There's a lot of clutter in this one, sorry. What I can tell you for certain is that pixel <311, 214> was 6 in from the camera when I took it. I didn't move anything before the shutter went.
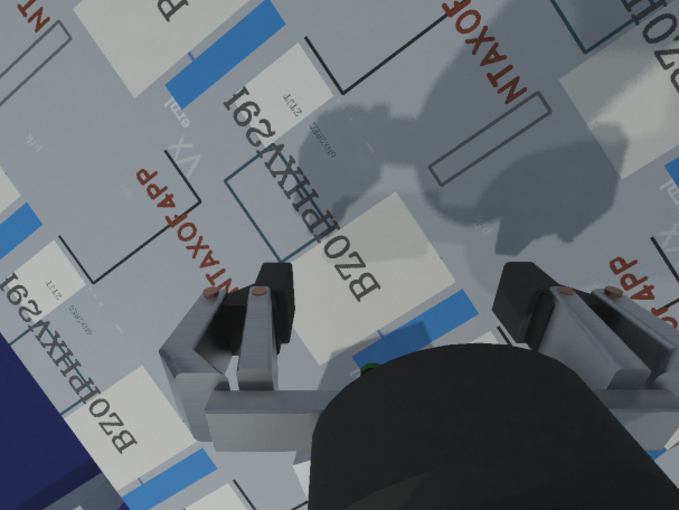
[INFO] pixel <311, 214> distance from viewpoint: 6 in
